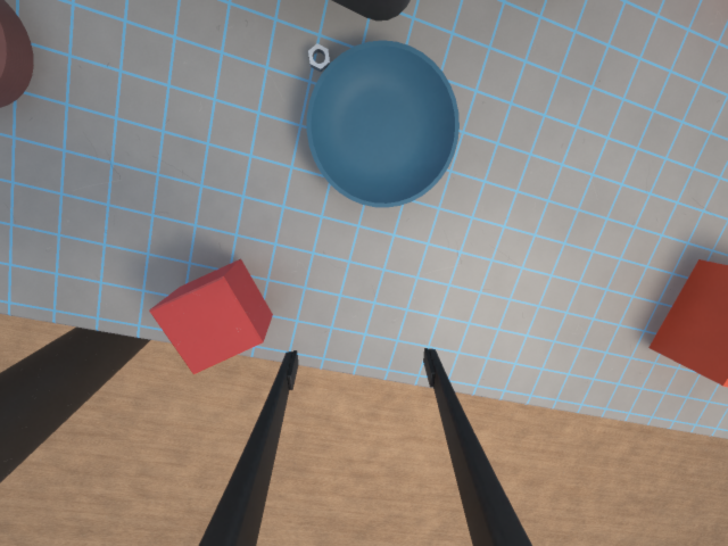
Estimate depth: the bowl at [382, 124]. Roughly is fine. about 9 in
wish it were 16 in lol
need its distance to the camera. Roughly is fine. about 9 in
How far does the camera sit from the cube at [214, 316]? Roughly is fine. about 8 in
